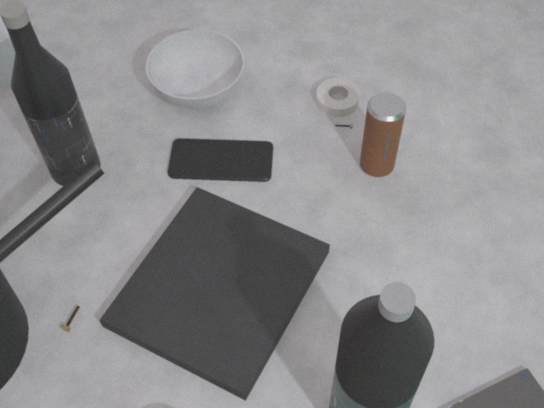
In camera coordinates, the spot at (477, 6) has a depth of 1272 mm.
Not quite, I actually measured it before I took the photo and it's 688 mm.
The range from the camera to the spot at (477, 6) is 688 mm.
